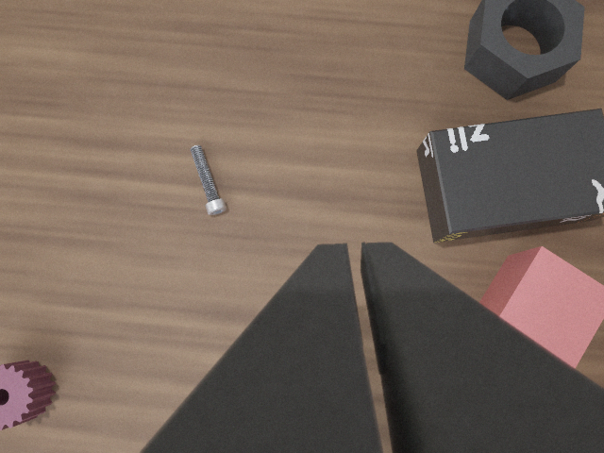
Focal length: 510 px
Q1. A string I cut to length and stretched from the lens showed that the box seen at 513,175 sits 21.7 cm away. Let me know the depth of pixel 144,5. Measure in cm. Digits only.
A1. 26.2

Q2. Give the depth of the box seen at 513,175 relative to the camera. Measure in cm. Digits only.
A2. 21.7

